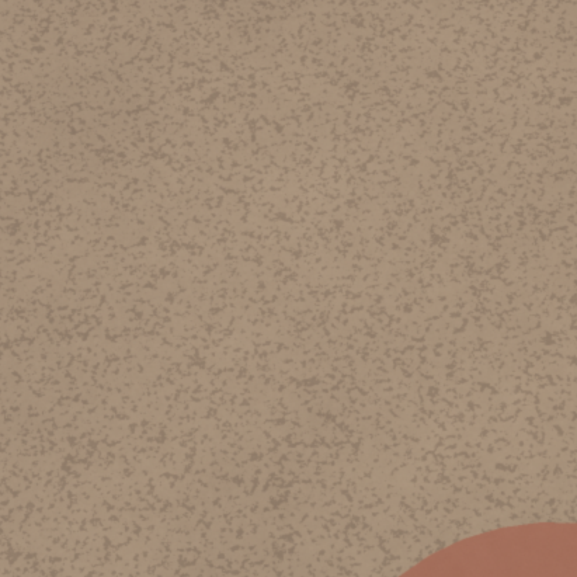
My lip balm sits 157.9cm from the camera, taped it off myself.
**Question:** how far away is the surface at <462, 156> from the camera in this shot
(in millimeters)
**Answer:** 334

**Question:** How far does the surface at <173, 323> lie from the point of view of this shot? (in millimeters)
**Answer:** 320

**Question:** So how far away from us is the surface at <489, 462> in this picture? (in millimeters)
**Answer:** 306

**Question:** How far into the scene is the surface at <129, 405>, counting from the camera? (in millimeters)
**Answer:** 313

